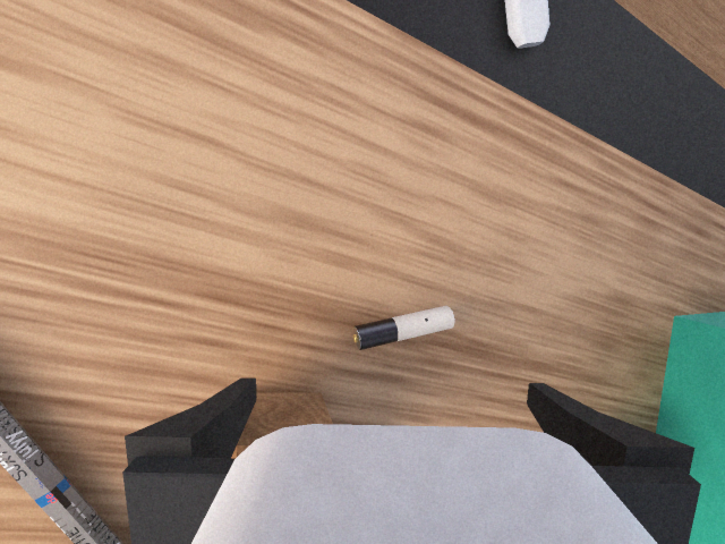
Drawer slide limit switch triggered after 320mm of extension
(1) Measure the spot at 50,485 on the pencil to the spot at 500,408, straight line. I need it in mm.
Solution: 190mm.
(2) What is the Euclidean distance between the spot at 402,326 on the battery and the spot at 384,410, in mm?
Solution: 45mm.
